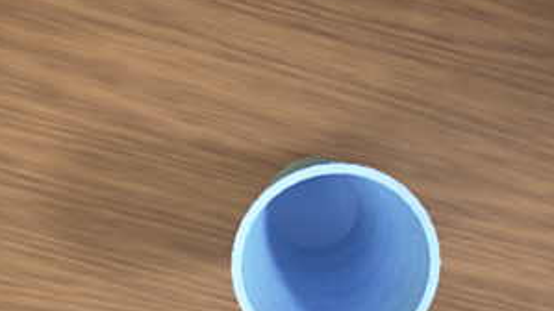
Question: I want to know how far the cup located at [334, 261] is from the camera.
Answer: around 0.287 m

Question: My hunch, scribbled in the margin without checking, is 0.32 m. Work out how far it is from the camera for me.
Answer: around 0.287 m

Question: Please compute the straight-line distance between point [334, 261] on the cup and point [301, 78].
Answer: around 0.09 m

